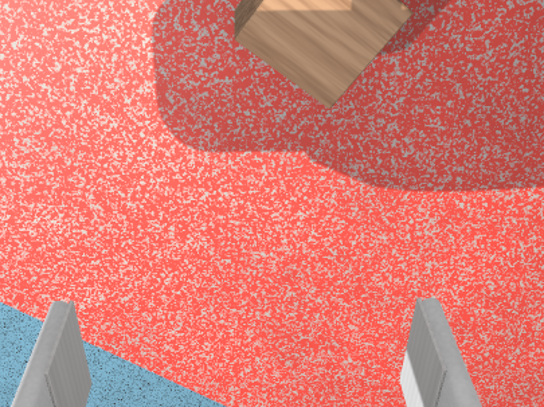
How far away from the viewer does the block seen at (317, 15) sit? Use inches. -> Approximately 9 inches.
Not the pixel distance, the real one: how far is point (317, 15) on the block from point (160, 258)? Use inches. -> Approximately 7.2 inches.
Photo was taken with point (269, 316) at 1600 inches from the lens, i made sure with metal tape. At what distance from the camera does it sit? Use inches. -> 1600 inches can't be right. It looks like about 15 inches.
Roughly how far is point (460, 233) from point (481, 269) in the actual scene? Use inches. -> Approximately 1.3 inches.
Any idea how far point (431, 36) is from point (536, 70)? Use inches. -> Approximately 2.3 inches.
